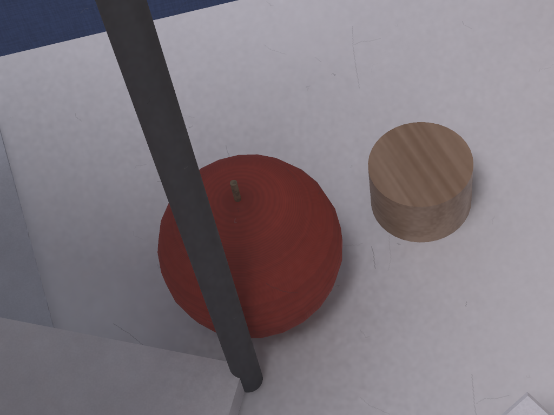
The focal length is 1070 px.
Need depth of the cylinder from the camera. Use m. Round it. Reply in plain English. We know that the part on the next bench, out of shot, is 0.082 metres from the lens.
Along the camera's viewing axis, the cylinder is 0.42 metres out.
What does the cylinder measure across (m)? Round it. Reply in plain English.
Edge to edge, the cylinder spans 0.04 metres.
